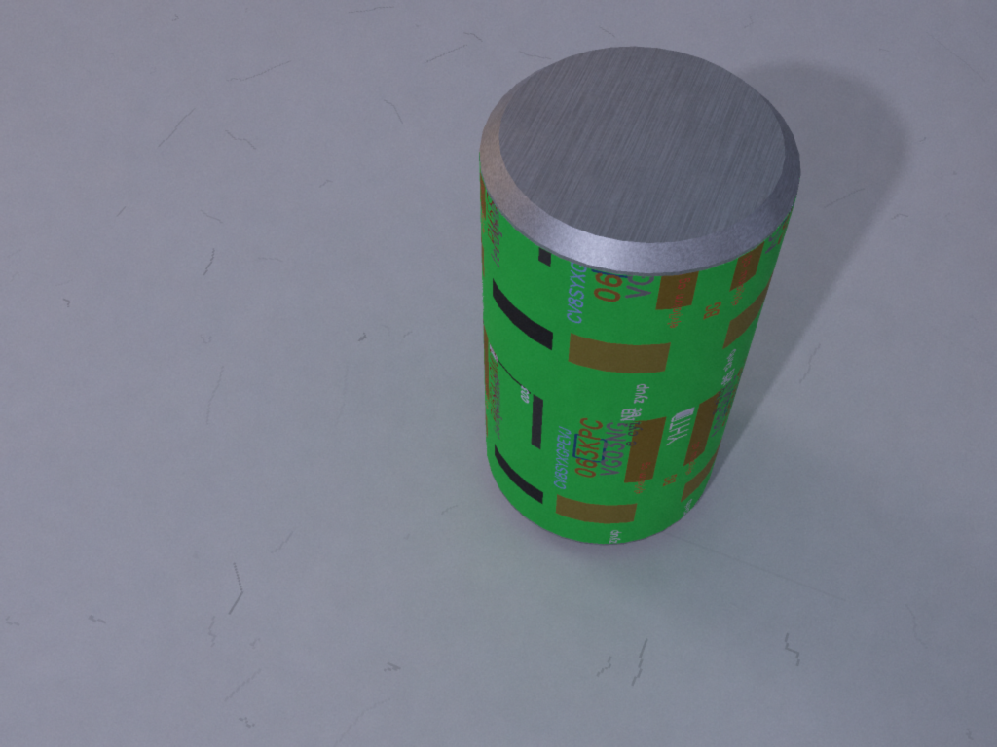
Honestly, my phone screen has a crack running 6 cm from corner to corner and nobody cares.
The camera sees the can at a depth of 21 cm.
